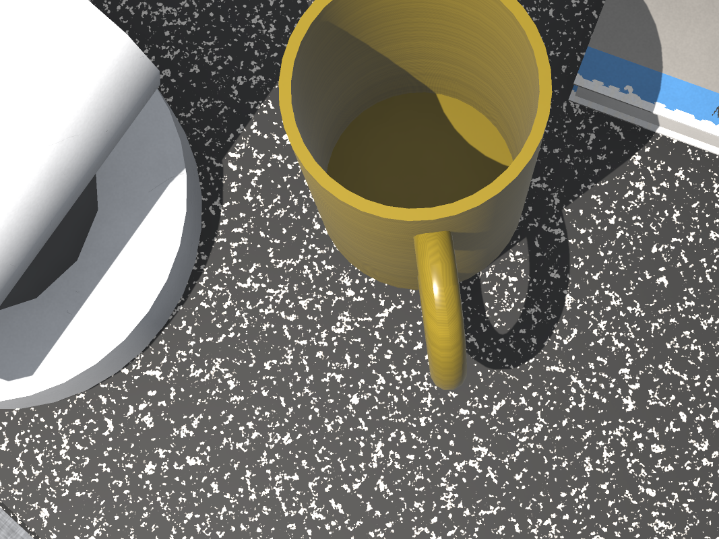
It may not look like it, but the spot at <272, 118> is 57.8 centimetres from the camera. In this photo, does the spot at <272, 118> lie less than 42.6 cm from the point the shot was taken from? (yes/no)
no
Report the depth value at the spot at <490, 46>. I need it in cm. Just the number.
48.3
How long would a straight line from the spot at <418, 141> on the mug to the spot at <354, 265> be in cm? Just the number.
5.6
